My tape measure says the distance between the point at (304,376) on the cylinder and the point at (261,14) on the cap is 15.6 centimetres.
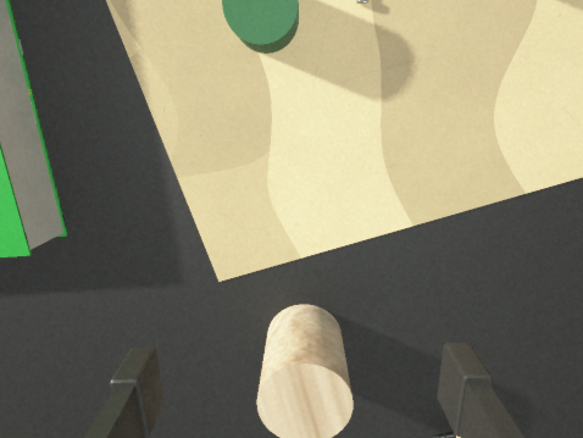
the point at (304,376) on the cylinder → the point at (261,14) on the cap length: 15.6 centimetres
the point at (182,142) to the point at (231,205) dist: 4.1 centimetres
